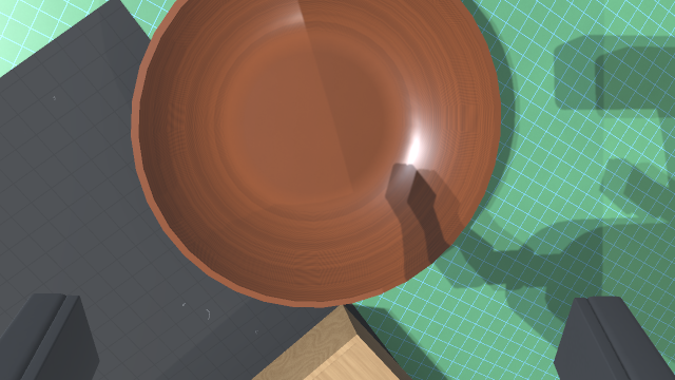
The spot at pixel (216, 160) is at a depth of 27 cm.
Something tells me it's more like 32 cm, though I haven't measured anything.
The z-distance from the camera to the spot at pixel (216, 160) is 27 cm.
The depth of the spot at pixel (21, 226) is 27 cm.
